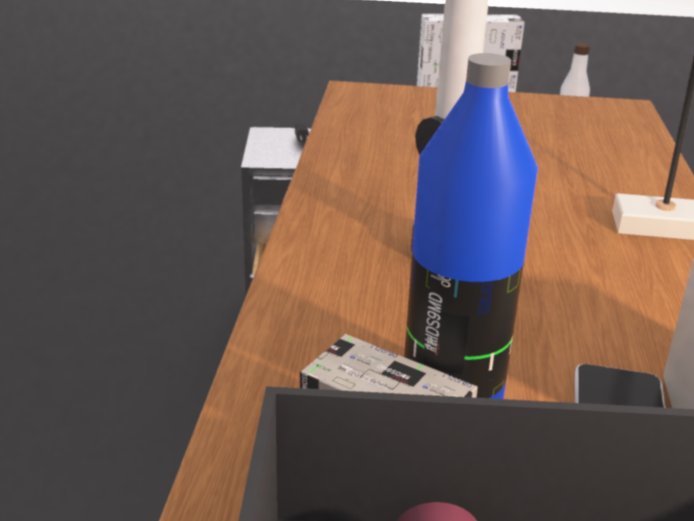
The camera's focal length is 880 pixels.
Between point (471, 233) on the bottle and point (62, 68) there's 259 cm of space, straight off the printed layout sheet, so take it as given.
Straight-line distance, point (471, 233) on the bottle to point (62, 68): 259 cm.
